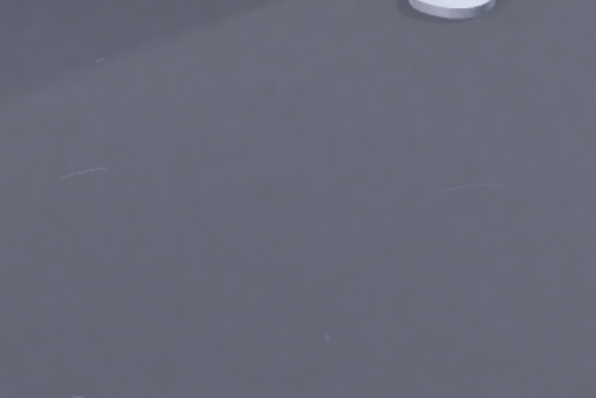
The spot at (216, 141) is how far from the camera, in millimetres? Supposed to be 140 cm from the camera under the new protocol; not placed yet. About 688 mm
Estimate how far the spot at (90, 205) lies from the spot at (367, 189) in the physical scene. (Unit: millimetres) About 70 mm
